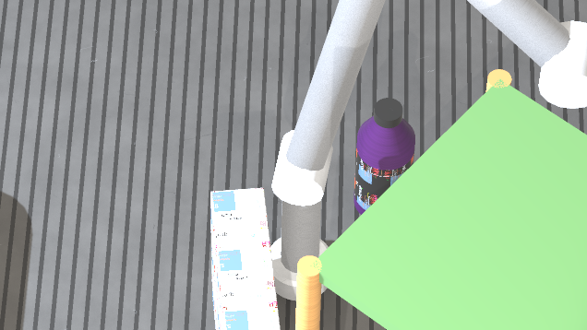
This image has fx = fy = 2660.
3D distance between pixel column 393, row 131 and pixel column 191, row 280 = 0.9 ft
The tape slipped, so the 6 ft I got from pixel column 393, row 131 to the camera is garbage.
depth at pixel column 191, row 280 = 9.3 ft
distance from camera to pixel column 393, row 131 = 9.1 ft
